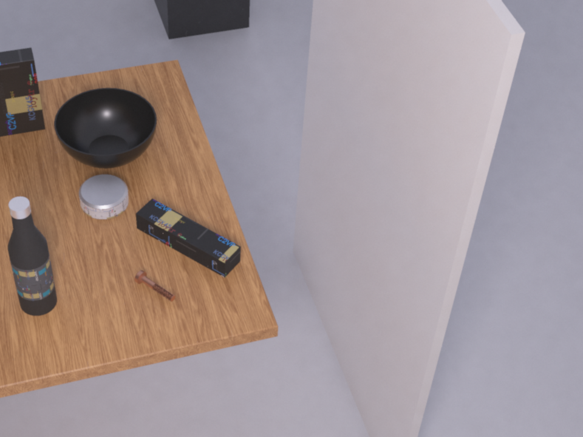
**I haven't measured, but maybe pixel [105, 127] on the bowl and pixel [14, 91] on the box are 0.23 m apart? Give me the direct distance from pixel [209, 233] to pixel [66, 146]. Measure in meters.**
0.31

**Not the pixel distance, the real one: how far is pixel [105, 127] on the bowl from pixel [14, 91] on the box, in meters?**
0.18

